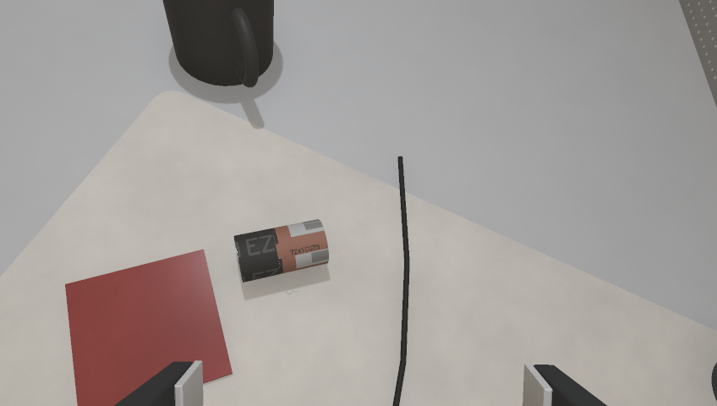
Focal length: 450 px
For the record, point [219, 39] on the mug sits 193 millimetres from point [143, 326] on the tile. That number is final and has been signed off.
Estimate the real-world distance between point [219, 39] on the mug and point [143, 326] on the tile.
193 millimetres

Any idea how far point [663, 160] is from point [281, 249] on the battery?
347 millimetres

